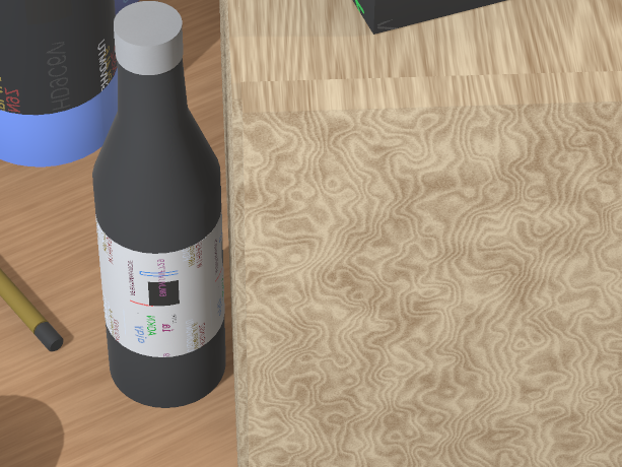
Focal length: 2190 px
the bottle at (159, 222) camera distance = 1010mm.
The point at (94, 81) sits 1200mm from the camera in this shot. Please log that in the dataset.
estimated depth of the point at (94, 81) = 1200mm.
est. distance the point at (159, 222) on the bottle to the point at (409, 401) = 166mm.
